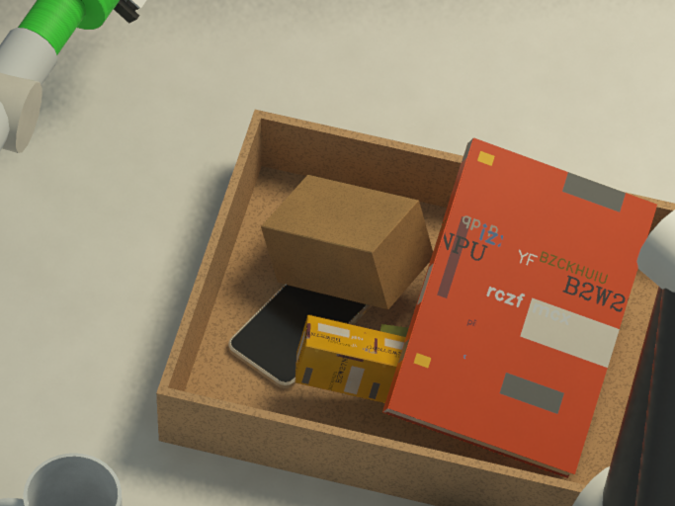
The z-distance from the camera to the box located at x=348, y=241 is 421 cm.
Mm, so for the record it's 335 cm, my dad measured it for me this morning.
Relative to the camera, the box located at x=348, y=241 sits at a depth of 335 cm.
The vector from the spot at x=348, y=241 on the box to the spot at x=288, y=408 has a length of 12 cm.
